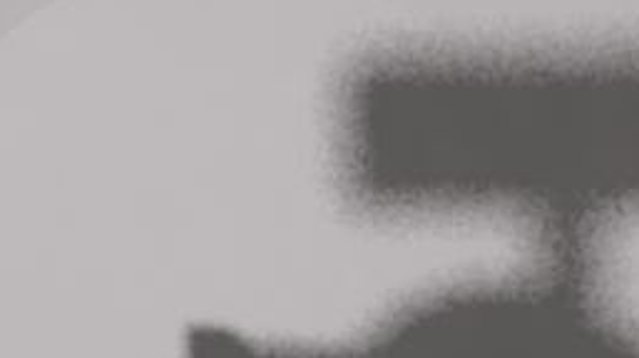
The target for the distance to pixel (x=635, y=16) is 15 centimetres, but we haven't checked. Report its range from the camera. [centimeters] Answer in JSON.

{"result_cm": 20.8}

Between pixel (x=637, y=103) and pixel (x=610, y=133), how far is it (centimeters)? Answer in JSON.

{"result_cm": 0.8}

